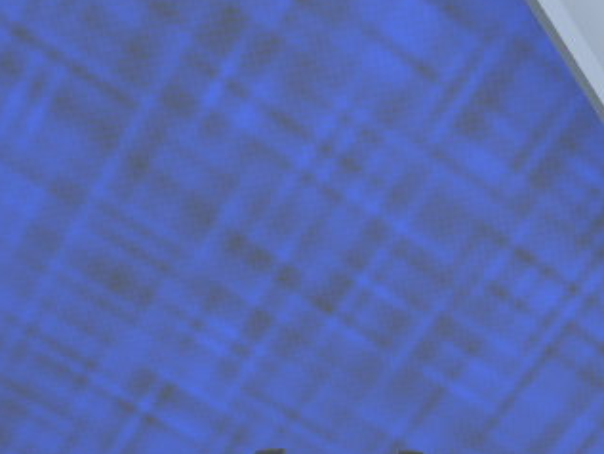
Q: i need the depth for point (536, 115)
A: ~133mm
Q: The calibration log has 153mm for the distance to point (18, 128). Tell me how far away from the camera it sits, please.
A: 153mm
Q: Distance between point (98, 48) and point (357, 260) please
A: ~70mm
